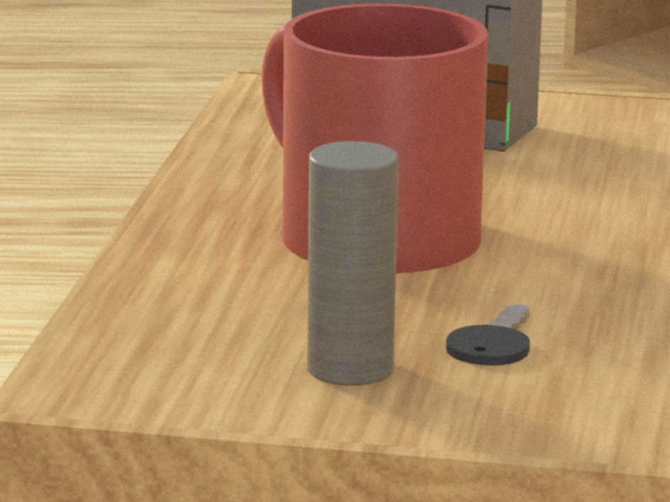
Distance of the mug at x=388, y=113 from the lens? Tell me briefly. 92.7 cm or so.
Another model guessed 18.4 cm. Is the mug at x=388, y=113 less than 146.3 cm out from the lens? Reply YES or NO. YES.
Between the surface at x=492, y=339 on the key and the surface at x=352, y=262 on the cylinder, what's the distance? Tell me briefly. Roughly 6.7 cm in a straight line.
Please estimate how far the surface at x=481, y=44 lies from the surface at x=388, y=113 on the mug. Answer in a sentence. I get 4.2 cm.
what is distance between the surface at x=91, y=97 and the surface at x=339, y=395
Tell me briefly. About 166.8 cm.
